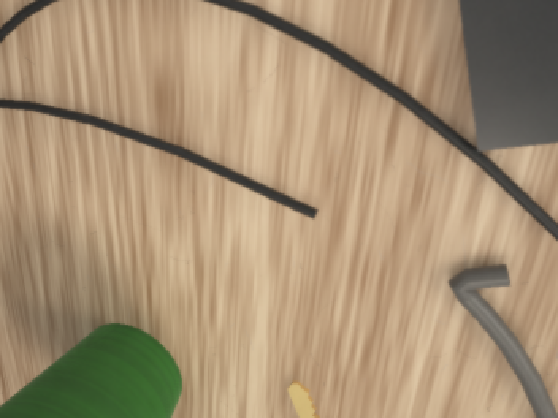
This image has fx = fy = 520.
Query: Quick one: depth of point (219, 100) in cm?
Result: approx. 17.7 cm
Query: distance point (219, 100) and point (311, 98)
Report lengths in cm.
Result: approx. 3.3 cm
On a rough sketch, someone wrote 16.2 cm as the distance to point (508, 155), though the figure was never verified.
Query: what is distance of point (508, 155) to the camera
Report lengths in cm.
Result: approx. 15.9 cm
